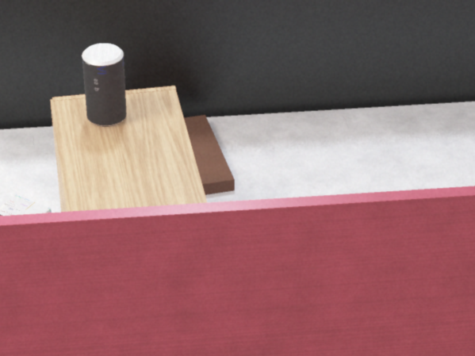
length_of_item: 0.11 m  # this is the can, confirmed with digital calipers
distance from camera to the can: 1.9 m
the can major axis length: 0.11 m
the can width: 0.05 m
